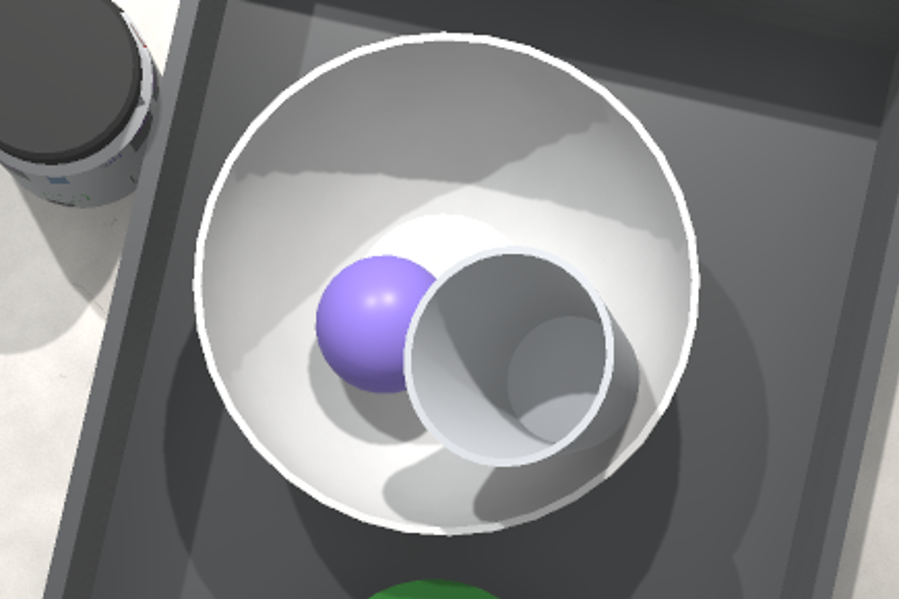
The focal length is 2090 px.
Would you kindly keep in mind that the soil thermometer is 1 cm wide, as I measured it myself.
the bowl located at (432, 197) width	20 cm
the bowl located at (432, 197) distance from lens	89 cm
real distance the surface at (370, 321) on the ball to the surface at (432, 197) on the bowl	8 cm
